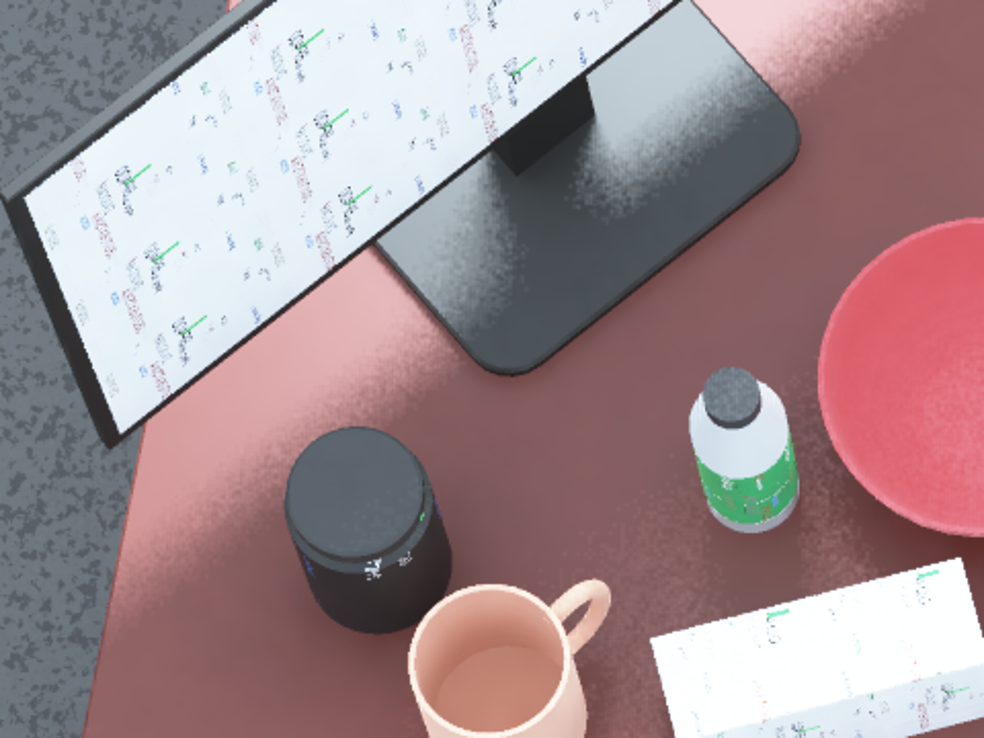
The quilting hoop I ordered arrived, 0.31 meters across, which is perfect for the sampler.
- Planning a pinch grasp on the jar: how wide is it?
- 0.08 meters.
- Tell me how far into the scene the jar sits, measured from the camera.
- 5.03 meters.
